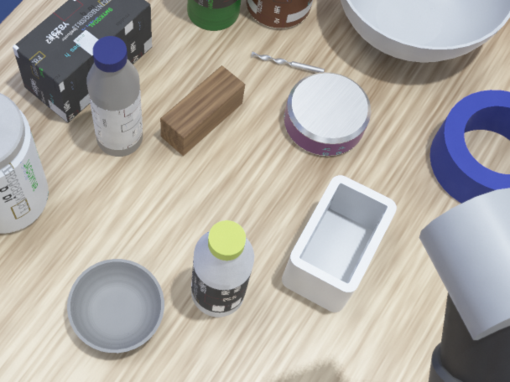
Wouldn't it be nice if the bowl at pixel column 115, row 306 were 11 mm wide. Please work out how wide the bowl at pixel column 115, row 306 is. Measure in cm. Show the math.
Distance ≈ 73.6 cm
Endpoints: (67, 305), (163, 305)
Span in the image = 163 − 67 = 96 px
Focal length ≈ 800 px
Real span = distance × span in the image / focal length = 73.6 × 96 / 800 = 8.8 cm
